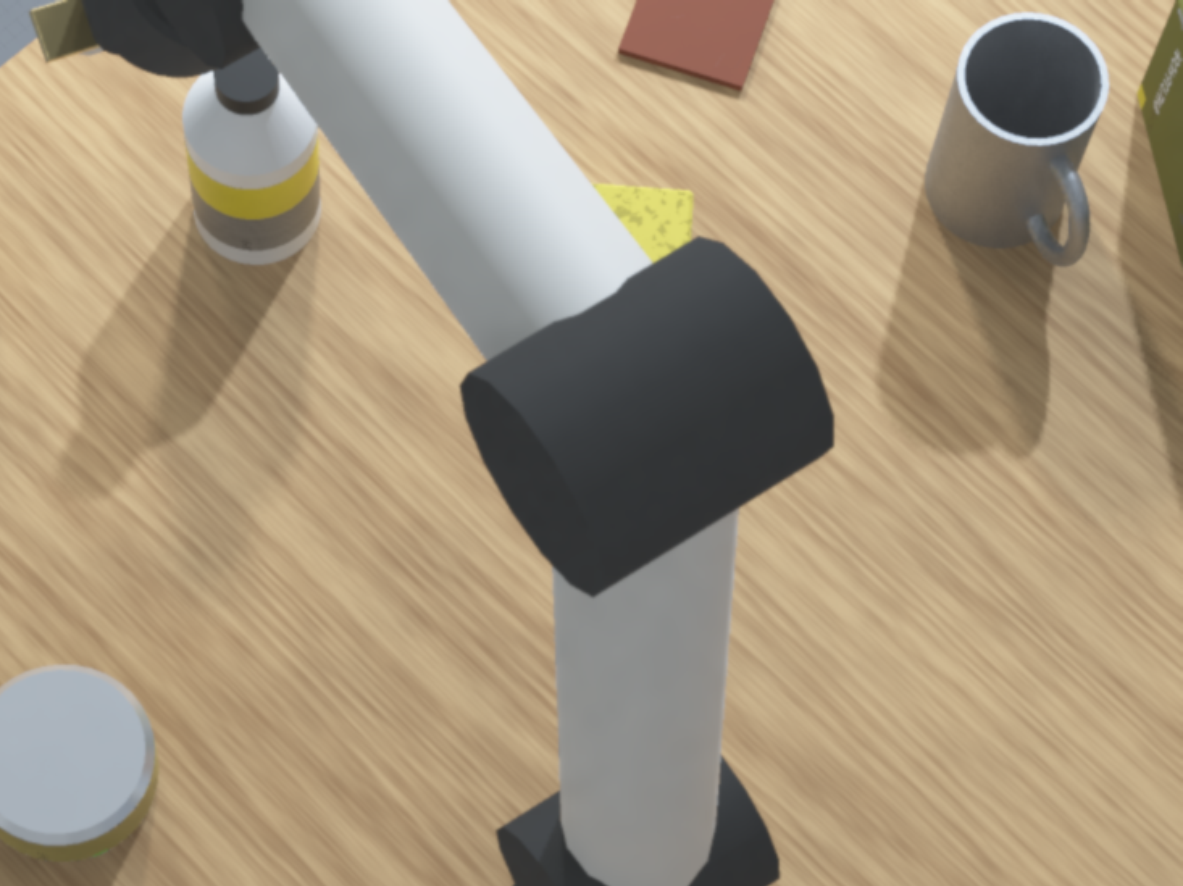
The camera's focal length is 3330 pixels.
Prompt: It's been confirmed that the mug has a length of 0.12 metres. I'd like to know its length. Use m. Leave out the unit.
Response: 0.12

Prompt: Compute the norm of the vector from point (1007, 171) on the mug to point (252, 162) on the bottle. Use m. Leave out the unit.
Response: 0.35

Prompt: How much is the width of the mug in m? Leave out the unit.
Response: 0.07

